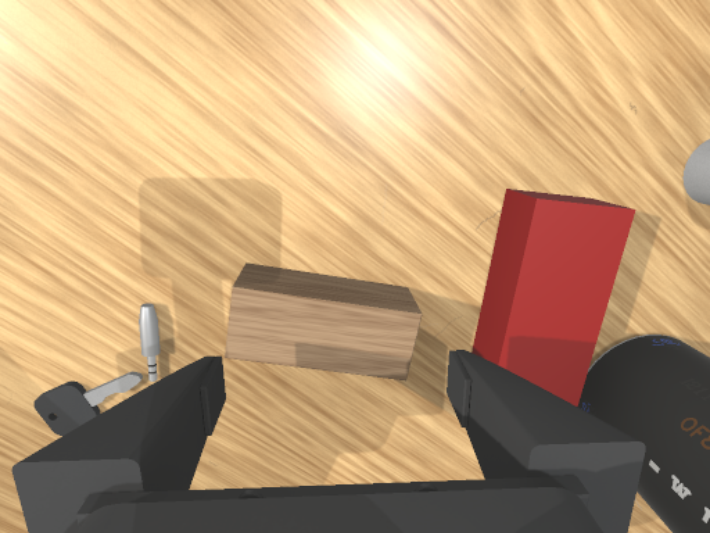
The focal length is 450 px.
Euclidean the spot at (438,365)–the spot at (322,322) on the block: 75 mm
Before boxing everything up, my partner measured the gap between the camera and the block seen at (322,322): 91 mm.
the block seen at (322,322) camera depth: 91 mm
